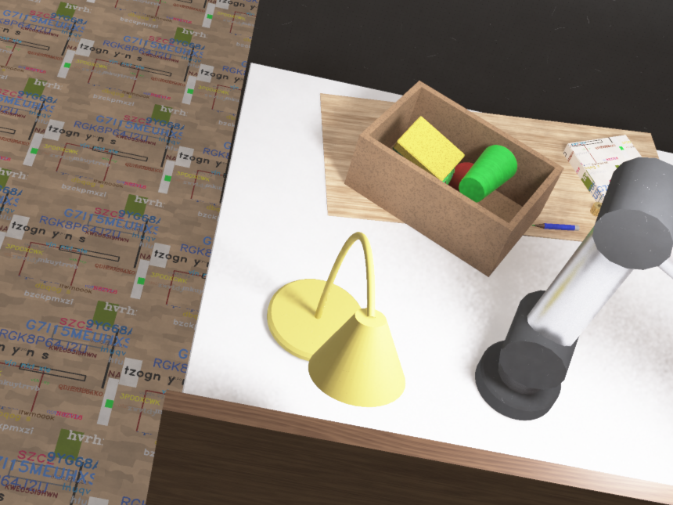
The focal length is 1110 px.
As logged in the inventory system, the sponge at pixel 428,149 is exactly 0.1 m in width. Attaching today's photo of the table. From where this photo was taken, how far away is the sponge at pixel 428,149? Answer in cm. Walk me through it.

True size ≈ 10.0 cm (given)
Edge pixels: (406, 132), (450, 170)
Apparent size = √((450 - 406)² + (170 - 132)²) = 58 px
Distance = focal length × true size / apparent size = 1110 × 10.0 / 58 = 191.4 cm
